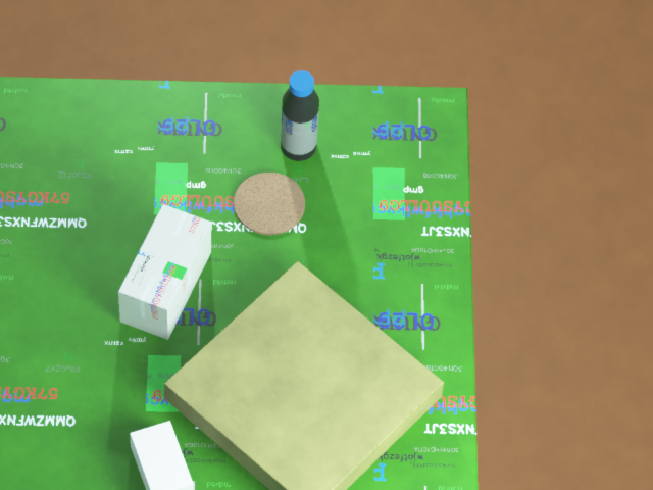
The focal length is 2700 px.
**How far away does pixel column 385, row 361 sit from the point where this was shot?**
10.6 ft

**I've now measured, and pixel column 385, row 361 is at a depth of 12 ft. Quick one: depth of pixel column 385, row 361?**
12 ft

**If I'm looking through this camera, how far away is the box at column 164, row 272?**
12 ft

